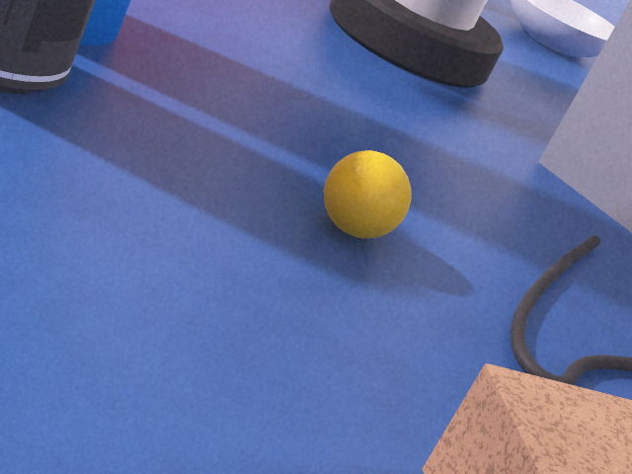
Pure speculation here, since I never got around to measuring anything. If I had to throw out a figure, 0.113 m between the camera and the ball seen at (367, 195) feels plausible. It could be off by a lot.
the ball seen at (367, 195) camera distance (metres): 0.568
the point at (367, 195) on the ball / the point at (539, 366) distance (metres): 0.112
